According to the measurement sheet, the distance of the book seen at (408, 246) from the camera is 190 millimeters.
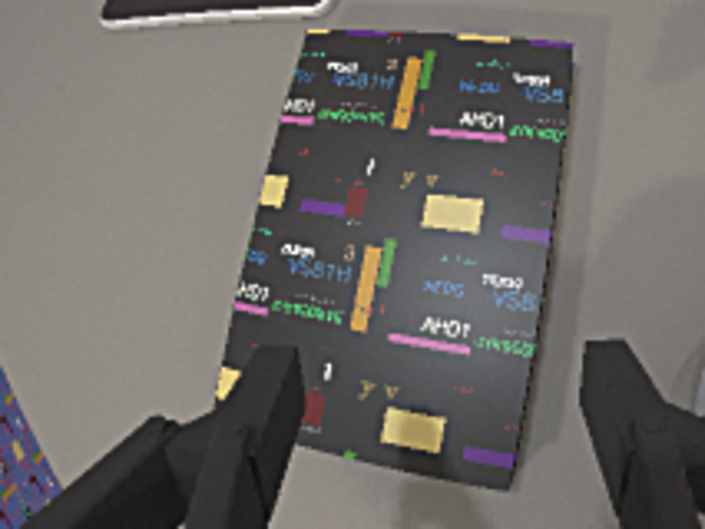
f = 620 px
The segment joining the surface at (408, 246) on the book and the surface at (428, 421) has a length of 54 millimeters.
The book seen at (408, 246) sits 190 millimeters from the camera.
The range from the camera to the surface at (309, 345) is 194 millimeters.
